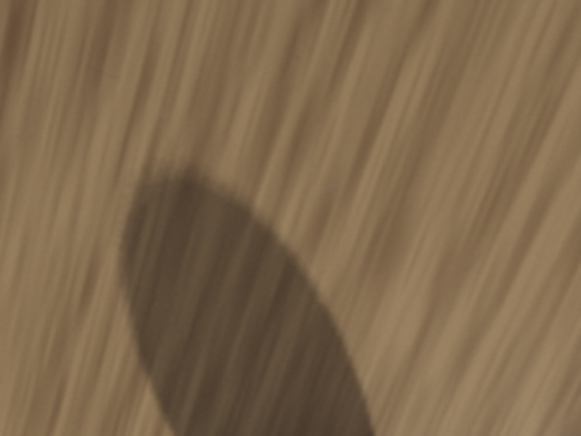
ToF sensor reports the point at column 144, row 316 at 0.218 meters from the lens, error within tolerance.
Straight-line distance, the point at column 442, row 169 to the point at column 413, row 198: 0.009 meters.
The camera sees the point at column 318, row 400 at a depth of 0.216 meters.
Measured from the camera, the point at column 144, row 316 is 0.218 meters away.
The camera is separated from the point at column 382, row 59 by 0.193 meters.
